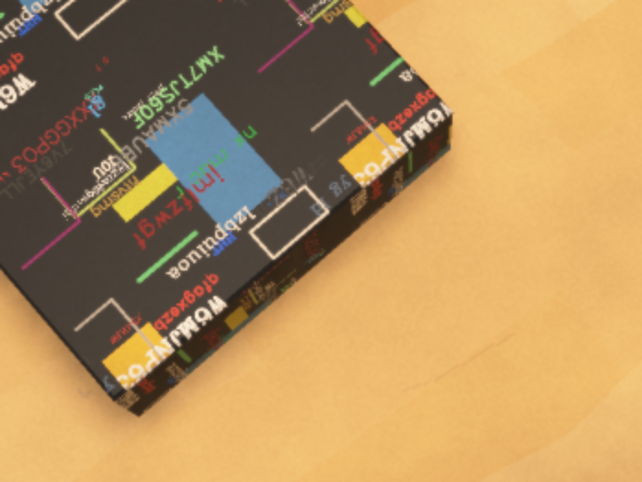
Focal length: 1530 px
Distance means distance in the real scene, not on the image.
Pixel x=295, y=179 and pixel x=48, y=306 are 2.1 inches apart.
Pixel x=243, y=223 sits 11.6 inches from the camera.
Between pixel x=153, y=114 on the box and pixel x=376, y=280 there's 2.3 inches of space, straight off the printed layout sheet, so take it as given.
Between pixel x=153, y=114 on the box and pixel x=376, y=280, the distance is 2.3 inches.
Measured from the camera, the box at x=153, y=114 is 11.9 inches away.
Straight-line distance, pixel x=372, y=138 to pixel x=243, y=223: 1.2 inches.
